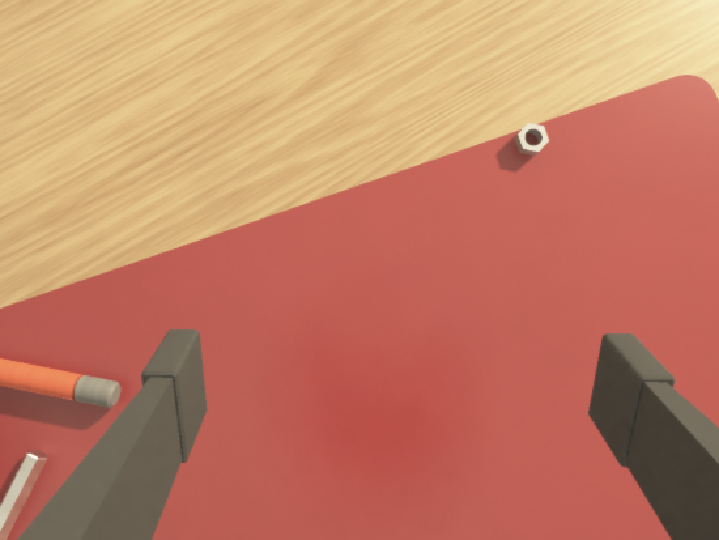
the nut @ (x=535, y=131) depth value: 8 in.
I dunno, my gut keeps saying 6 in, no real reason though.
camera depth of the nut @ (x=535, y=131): 8 in.
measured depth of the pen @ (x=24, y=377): 8 in.
